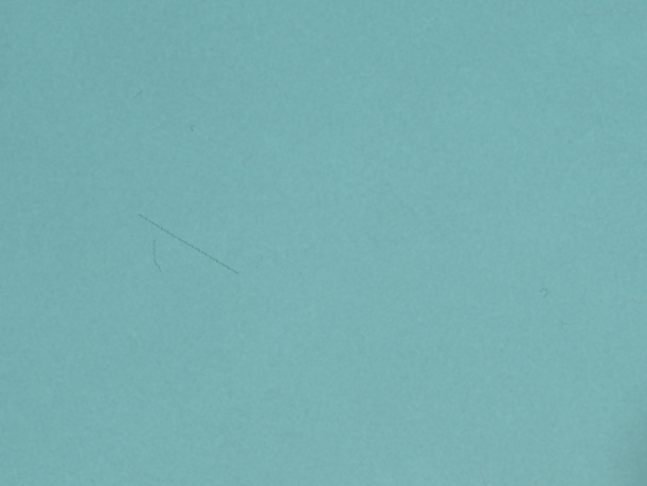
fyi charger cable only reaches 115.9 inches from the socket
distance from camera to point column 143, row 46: 22.7 inches.
